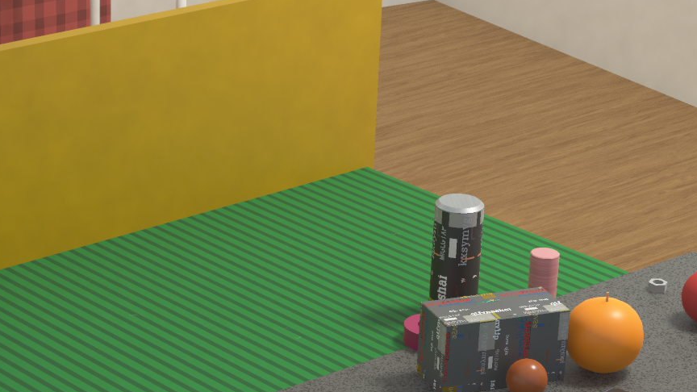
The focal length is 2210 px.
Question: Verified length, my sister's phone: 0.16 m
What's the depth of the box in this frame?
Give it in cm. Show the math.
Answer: Real size ≈ 15.4 cm
Edge pixels: (418, 351), (567, 332)
Size in pixels = sqrt((567 - 418)^2 + (351 - 332)^2) = 150 px
Distance from the camera = focal length * real size / size in pixels = 2210 * 15.4 / 150 = 226.9 cm
